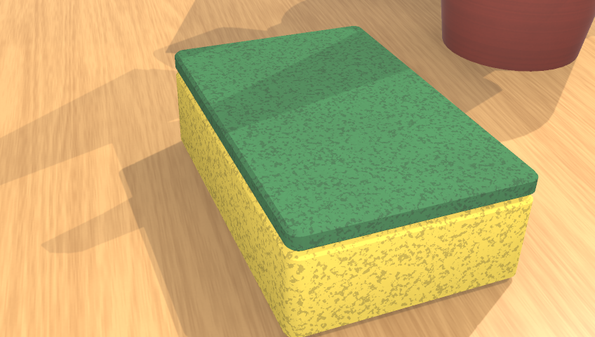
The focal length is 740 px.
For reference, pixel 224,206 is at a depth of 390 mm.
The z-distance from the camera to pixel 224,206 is 390 mm.
